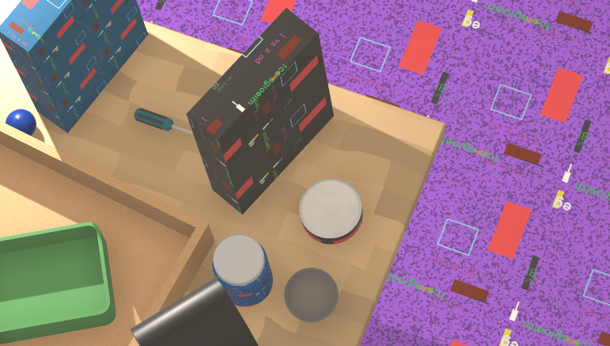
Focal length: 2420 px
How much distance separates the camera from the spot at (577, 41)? 4.2 meters
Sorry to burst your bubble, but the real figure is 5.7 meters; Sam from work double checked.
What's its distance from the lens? 5.7 meters
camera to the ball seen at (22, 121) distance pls 4.5 meters
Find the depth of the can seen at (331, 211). 4.4 meters
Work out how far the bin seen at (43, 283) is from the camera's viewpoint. 4.5 meters
